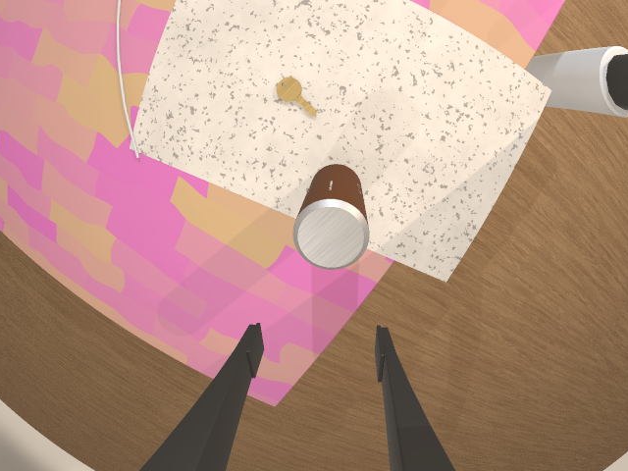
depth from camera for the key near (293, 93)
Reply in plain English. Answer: 305 mm.
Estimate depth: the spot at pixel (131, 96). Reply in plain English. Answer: Roughly 320 mm from the viewpoint.
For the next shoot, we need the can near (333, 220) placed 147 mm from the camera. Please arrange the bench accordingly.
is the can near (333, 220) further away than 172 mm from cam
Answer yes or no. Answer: Yes.
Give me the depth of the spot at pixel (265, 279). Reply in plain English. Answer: It's roughly 397 mm from the lens.
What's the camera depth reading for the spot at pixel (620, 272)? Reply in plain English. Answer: The spot at pixel (620, 272) sits about 1047 mm away.
